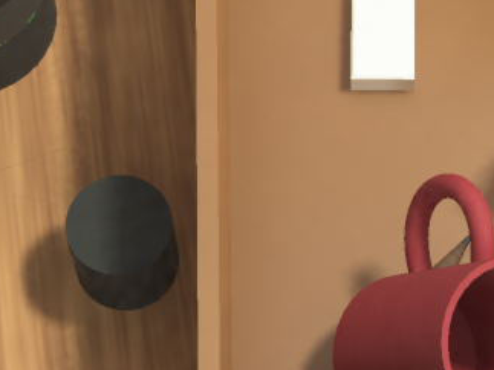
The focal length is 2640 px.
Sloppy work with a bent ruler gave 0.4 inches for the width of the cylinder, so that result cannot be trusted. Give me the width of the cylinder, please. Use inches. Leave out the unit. 1.7
